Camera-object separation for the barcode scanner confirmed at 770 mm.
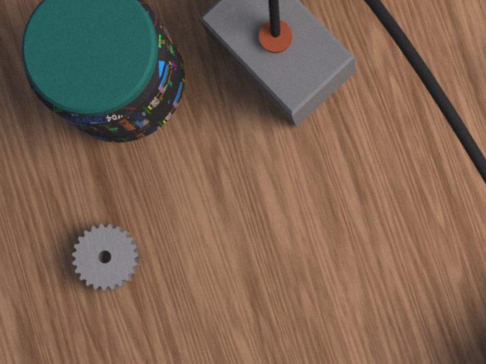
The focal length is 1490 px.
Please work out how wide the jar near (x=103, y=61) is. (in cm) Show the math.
Distance ≈ 87.2 cm
Edge pixels: (64, 118), (144, 1)
Size in the image = √((144 - 64)² + (118 - 1)²) = 142 px
True size = distance × size in the image / focal length = 87.2 × 142 / 1490 = 8.3 cm
